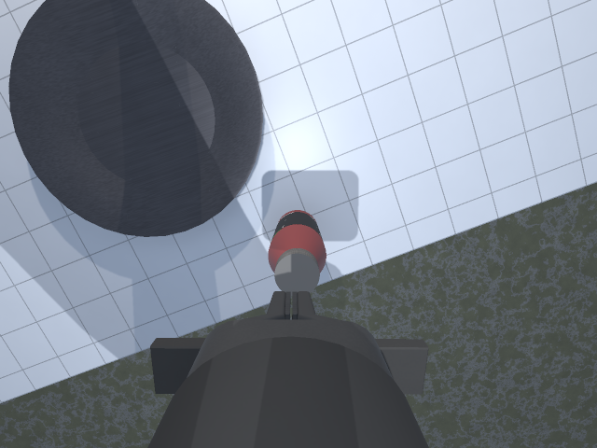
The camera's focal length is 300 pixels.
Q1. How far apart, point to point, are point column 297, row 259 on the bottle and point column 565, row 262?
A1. 1622 millimeters or so.

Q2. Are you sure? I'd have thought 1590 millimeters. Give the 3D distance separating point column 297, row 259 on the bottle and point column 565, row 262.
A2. About 1622 millimeters, straight-line.

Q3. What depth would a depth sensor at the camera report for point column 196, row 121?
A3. Approximately 306 millimeters.

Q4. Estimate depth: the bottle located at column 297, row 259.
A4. It's 193 millimeters away.

